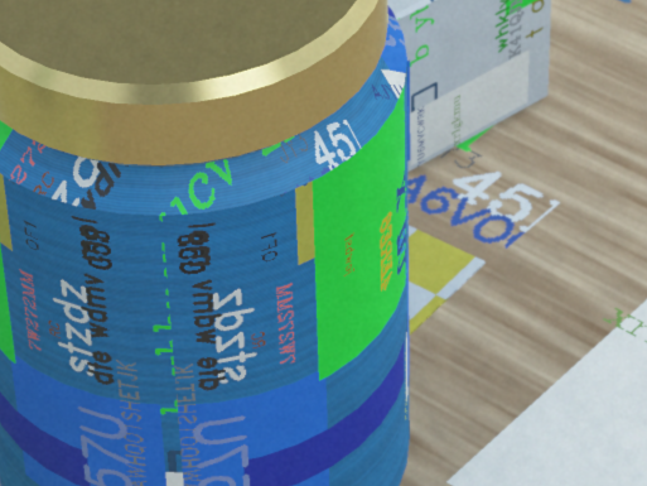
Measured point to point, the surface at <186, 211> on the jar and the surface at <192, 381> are 3.4 centimetres apart.
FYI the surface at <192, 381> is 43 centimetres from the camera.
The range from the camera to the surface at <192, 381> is 43 centimetres.
